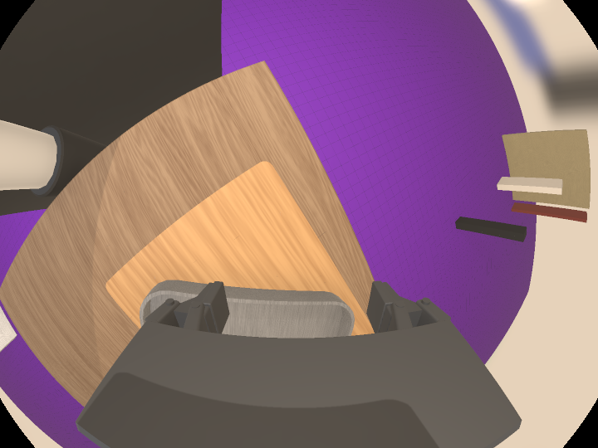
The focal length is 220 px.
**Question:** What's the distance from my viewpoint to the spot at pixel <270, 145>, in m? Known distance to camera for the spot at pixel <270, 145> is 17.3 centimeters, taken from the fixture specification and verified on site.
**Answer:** 0.173 metres

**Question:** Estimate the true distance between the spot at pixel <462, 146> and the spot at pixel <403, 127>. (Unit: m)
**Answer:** 0.522 metres

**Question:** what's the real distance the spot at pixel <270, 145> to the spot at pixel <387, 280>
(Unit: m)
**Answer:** 0.871 metres

